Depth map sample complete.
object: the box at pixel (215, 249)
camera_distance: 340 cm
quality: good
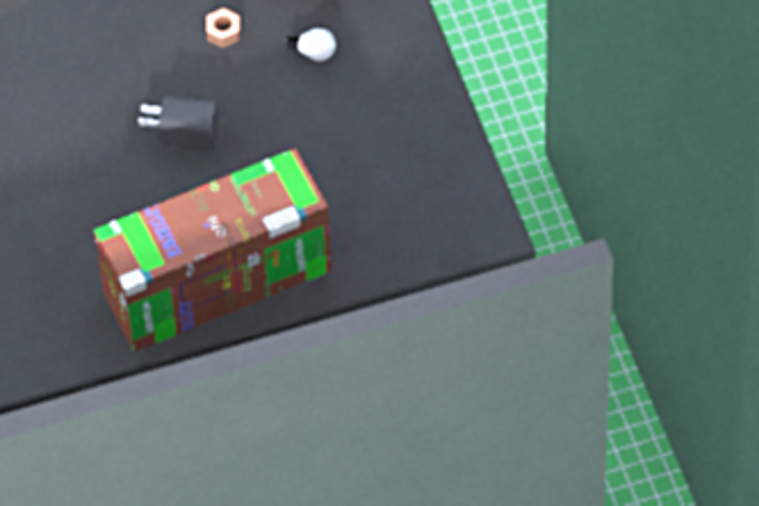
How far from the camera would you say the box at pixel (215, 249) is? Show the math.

Distance from the camera: about 340.0 cm (your figure)
There's nothing to calculate: the depth is 340.0 cm.
